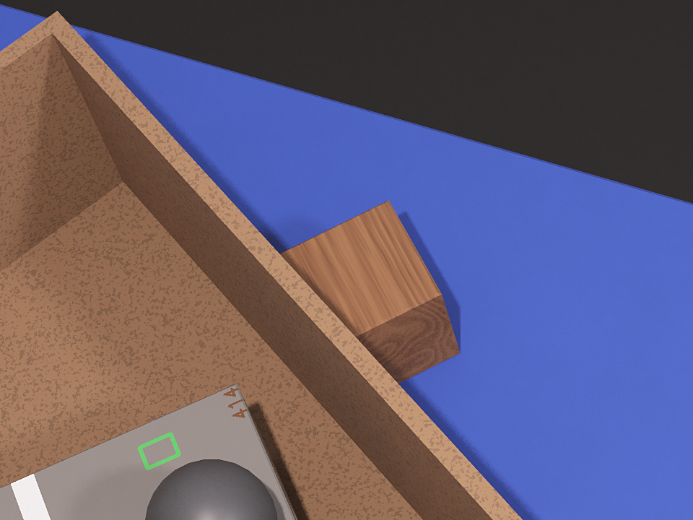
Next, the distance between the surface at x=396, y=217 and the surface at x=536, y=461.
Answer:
11.7 cm
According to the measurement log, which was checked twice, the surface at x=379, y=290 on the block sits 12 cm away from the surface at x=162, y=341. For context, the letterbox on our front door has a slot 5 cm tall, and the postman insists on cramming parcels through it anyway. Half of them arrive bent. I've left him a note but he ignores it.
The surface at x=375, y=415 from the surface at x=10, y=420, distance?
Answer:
20.5 cm
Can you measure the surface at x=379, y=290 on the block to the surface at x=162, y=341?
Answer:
12 cm
